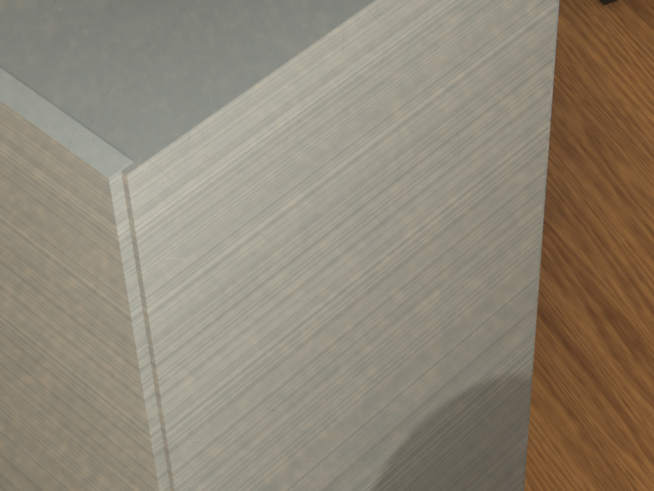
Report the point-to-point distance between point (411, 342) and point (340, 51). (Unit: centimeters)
24.5
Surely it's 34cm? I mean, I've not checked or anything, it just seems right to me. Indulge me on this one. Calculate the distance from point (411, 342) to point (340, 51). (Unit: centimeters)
24.5
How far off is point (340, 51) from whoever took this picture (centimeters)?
85.5
